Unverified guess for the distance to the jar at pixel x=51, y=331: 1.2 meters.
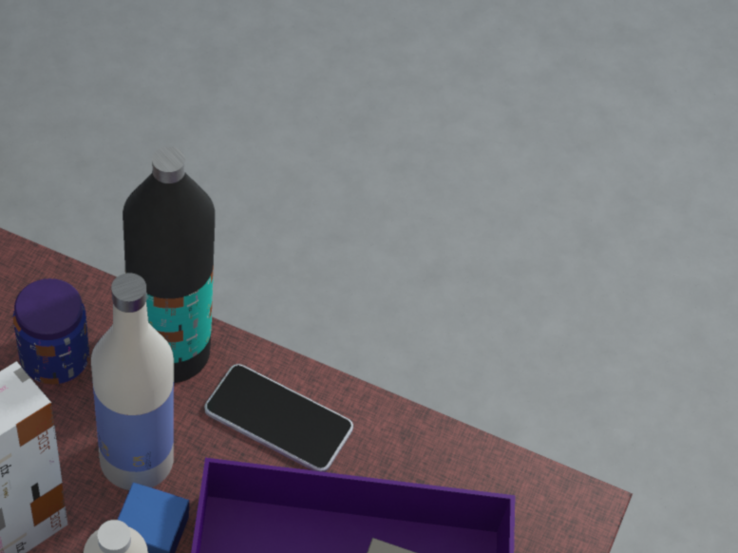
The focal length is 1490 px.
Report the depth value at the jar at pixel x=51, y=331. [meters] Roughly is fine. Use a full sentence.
The camera depth at the jar at pixel x=51, y=331 is 1.5 meters.
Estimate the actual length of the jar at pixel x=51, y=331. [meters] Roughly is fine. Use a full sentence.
The span of the jar at pixel x=51, y=331 along its longest direction is 0.1 meters.
